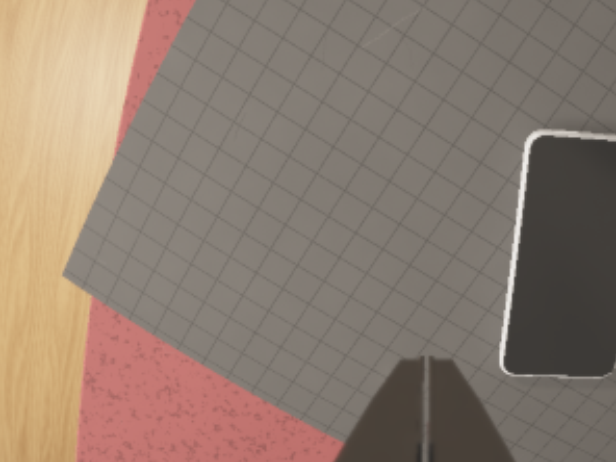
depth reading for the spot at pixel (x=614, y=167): 37.2 centimetres
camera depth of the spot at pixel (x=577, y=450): 45.2 centimetres
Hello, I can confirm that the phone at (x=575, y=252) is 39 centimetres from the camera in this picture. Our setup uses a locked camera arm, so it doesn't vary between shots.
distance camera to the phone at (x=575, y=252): 39 centimetres
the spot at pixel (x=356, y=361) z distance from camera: 44.6 centimetres
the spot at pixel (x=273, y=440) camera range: 48.1 centimetres
